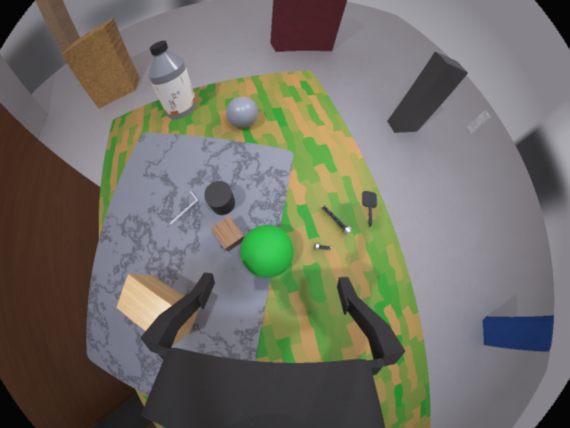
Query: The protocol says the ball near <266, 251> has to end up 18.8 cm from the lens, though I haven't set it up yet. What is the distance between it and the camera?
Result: approximately 21.8 cm
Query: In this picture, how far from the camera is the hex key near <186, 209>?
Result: approximately 28.7 cm
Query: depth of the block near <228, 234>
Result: approximately 25.8 cm
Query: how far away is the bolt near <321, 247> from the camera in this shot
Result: approximately 28.7 cm
